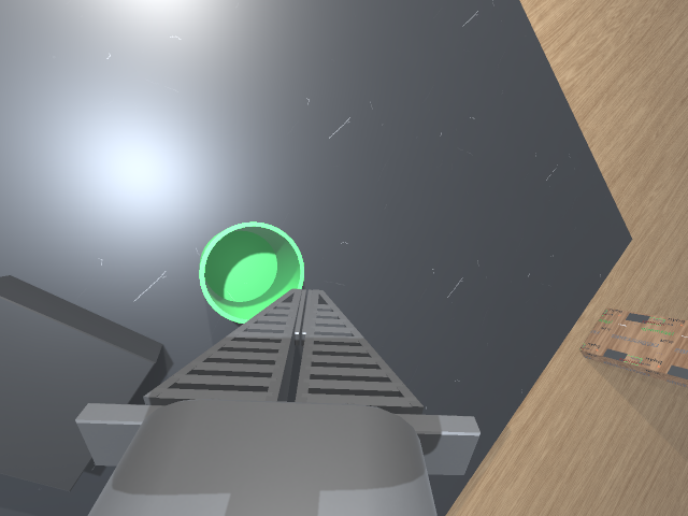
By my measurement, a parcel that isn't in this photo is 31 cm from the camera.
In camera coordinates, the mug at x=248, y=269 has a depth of 30.1 cm.
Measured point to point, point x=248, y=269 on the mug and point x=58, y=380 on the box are 14.7 cm apart.
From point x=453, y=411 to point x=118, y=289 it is 38.2 cm.
